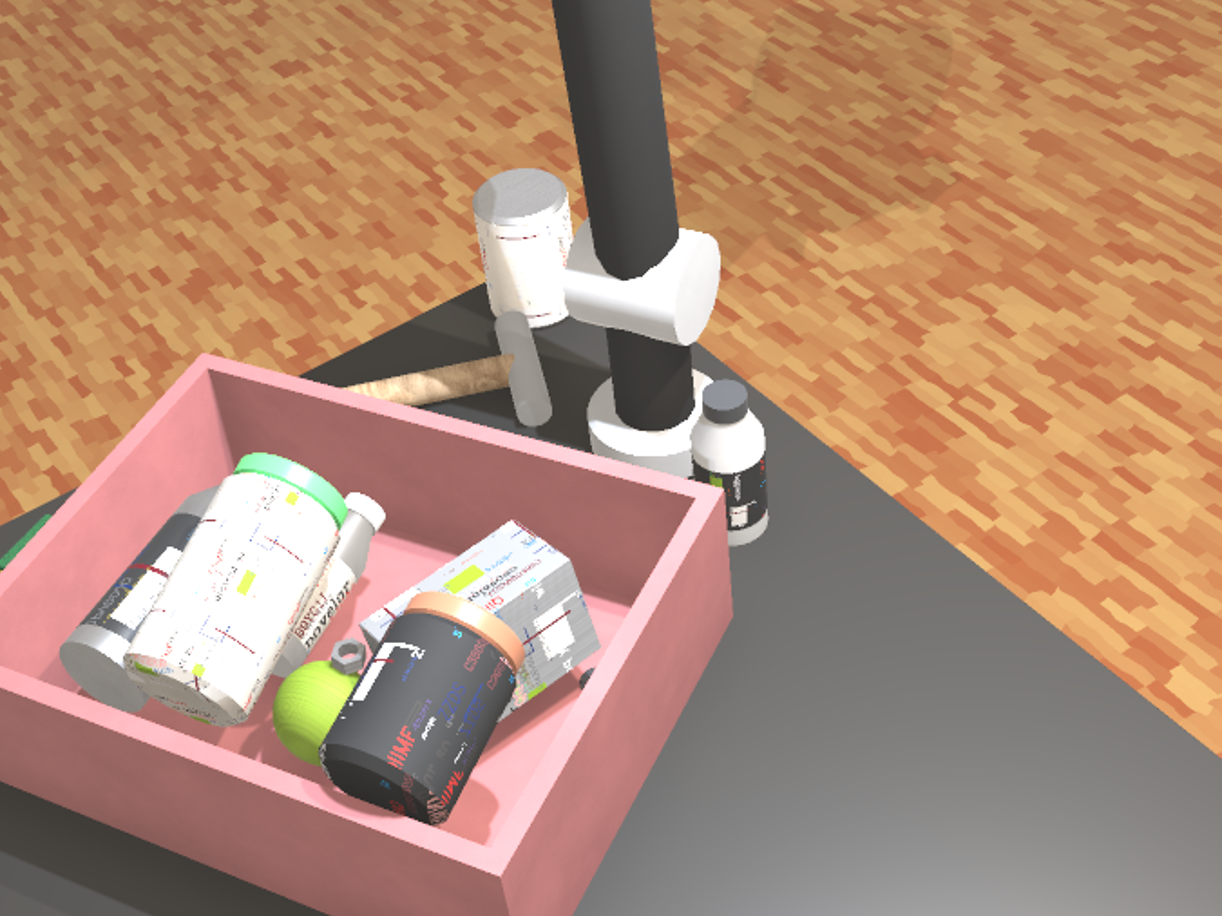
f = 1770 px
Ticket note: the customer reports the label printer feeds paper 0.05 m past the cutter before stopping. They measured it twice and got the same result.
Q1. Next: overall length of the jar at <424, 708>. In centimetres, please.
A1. The longest visible dimension of the jar at <424, 708> is 12.1 centimetres.

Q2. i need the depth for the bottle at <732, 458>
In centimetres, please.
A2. The bottle at <732, 458> has a depth from the camera of 116.6 centimetres.

